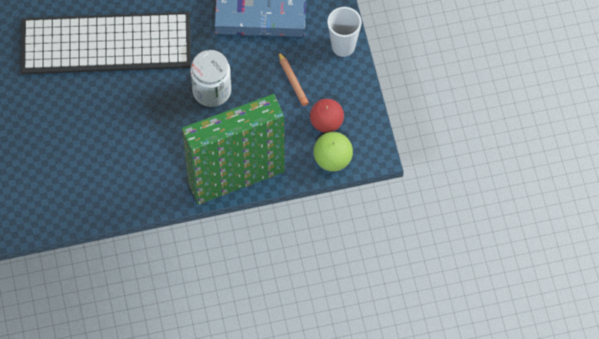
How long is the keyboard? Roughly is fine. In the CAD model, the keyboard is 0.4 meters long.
0.4 meters
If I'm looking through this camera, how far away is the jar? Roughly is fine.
4.7 meters
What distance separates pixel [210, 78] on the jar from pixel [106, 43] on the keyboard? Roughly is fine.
0.3 meters
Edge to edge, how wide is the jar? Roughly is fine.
0.1 meters
